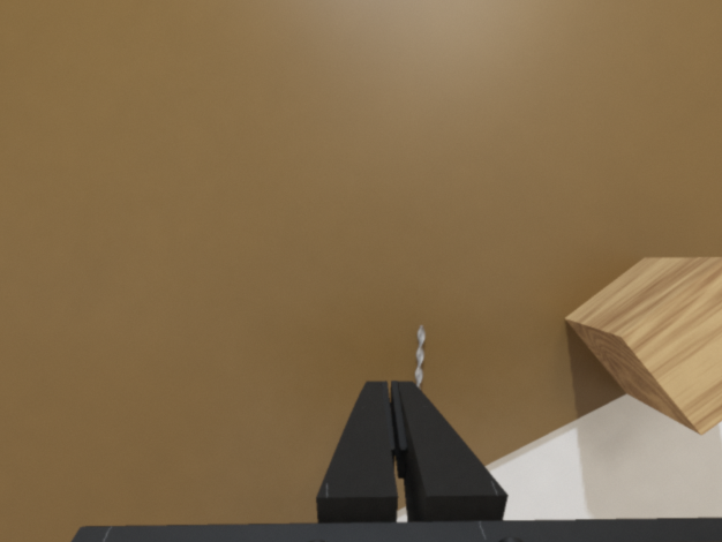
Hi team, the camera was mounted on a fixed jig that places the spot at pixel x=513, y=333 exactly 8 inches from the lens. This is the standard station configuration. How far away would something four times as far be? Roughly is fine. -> 32 inches.
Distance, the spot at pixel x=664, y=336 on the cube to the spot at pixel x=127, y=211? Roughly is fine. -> 10 inches.
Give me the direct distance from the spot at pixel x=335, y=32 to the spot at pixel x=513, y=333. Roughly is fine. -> 7 inches.
